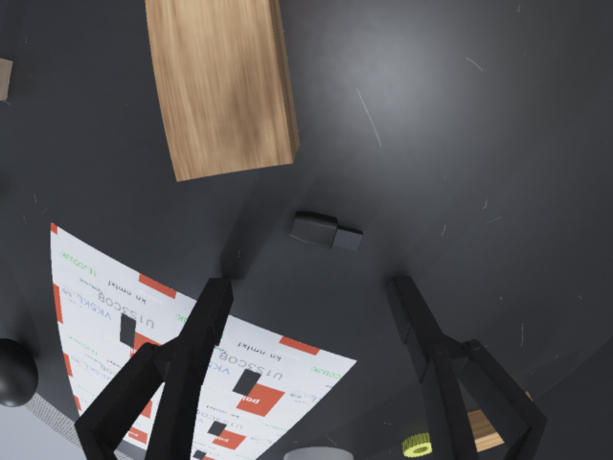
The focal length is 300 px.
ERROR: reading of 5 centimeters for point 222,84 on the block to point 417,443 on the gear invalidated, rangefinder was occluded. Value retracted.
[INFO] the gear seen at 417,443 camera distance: 21 centimeters
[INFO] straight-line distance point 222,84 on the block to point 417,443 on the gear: 29 centimeters
